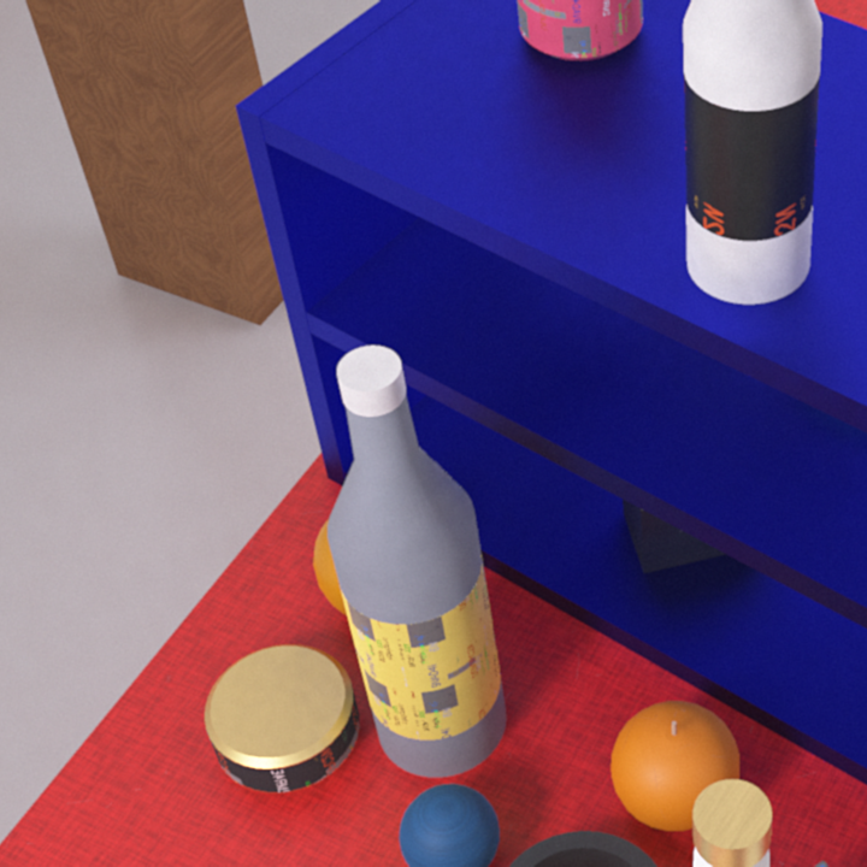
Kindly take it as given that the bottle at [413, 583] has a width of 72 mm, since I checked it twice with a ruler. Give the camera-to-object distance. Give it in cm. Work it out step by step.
Physical size = 7.2 cm, as given
Edge pixels: (339, 578), (478, 543)
Apparent size = √((478 - 339)² + (578 - 543)²) = 143 px
Focal length ≈ 1790 px
Depth = focal length · physical size / apparent size = 1790 · 7.2 / 143 = 90.1 cm
